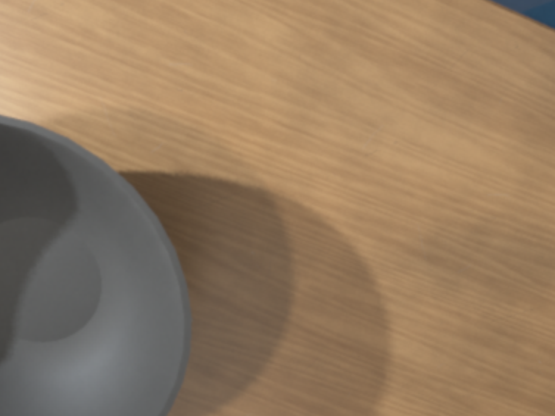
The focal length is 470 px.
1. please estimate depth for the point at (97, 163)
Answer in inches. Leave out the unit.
7
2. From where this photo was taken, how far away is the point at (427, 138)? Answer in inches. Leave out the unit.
9
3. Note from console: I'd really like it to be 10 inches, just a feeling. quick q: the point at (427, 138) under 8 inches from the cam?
No
